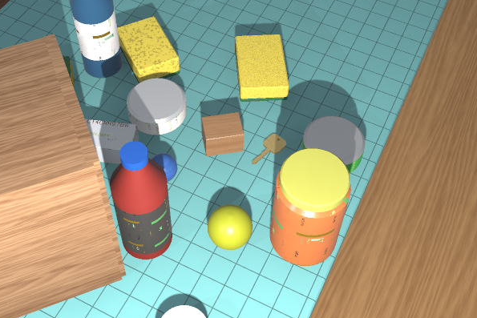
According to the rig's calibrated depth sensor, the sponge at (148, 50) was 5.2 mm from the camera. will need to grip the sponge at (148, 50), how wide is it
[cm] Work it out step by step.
5.2 mm can't be right, so I'll go by the picture.
Depth: about 103.8 cm
Edge pixels: (128, 61), (168, 40)
Size in the image = sqrt((168 - 128)^2 + (61 - 40)^2) = 45 px
Focal length: about 680 px
Physical size = depth * size in the image / focal length = 103.8 * 45 / 680 = 6.9 cm
